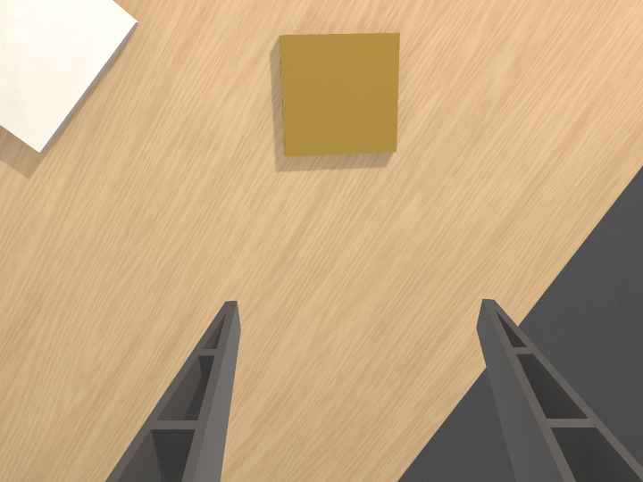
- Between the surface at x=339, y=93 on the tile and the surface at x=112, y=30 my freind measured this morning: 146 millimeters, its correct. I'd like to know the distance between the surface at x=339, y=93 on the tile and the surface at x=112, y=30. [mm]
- 146 millimeters
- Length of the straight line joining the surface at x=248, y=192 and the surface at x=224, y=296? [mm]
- approximately 83 millimeters
